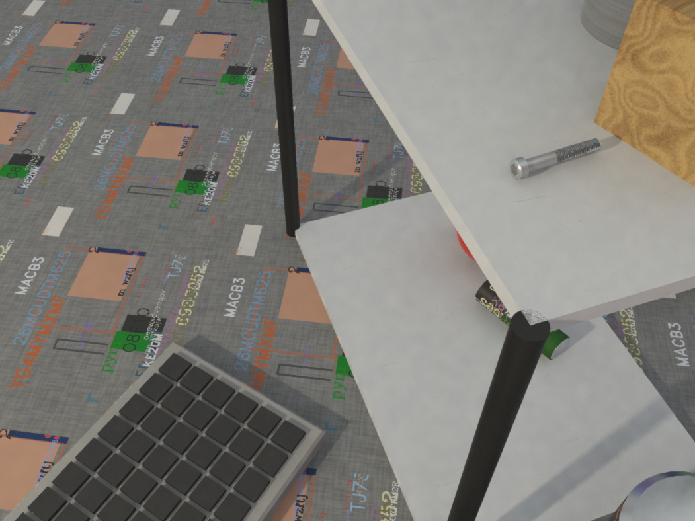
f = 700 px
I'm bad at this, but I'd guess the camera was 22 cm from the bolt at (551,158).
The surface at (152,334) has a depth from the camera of 51 cm.
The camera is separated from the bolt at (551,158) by 26 cm.
